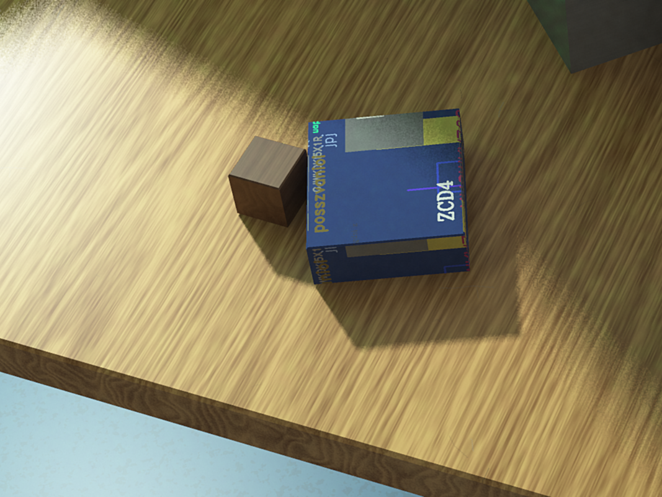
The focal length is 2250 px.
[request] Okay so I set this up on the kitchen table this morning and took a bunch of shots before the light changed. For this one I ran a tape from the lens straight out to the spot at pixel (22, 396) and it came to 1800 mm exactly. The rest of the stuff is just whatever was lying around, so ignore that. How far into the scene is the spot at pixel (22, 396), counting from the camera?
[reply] Depth: 1800 mm.
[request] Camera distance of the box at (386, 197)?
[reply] 937 mm from the camera.
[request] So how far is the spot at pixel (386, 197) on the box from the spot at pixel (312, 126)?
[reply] Straight line: 55 mm.
